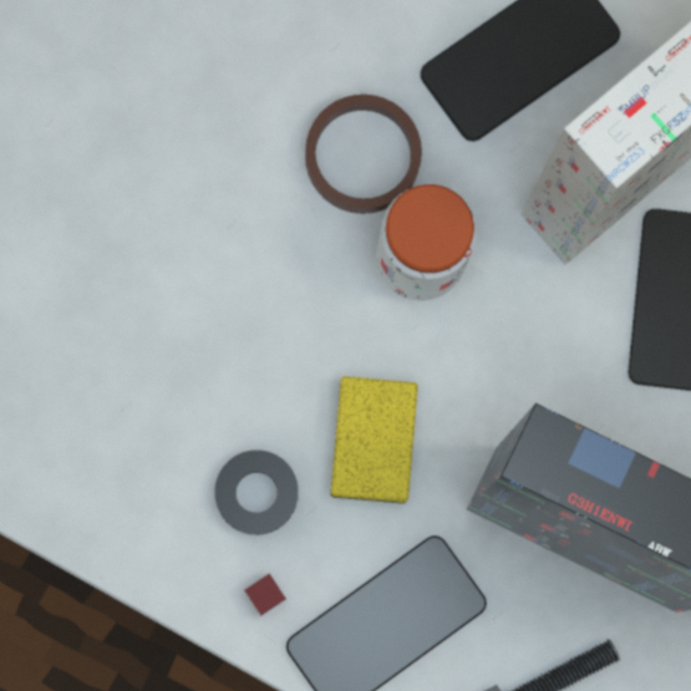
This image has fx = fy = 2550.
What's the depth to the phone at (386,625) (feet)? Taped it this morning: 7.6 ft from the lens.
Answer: 7.6 ft
